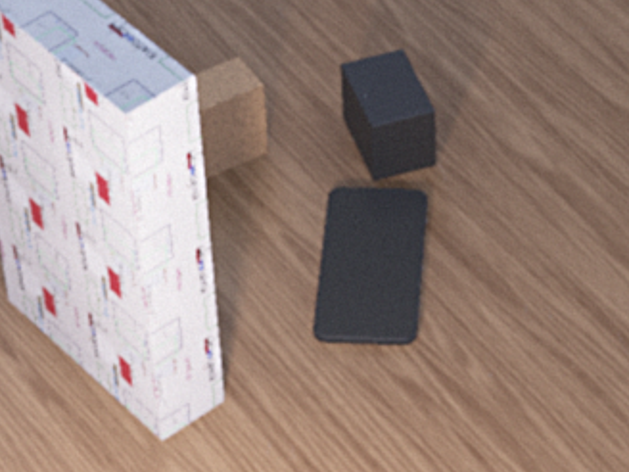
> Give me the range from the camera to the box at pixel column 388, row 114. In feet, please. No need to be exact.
7
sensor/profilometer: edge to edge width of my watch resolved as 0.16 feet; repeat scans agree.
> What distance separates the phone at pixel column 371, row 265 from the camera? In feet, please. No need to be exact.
7
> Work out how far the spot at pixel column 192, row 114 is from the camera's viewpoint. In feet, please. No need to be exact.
6
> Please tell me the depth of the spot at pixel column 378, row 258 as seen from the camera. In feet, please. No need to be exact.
7
